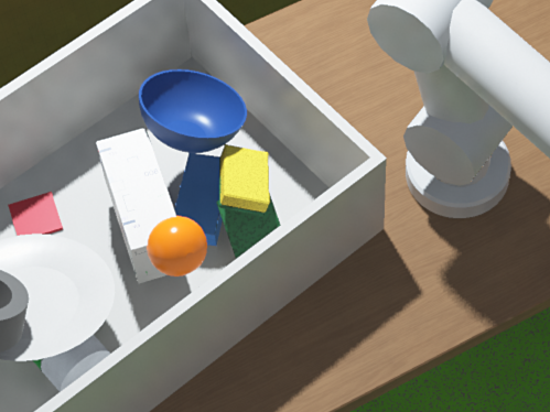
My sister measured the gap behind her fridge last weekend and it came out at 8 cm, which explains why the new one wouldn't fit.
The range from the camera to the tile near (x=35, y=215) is 202 cm.
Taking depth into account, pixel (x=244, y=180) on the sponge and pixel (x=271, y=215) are 7 cm apart.
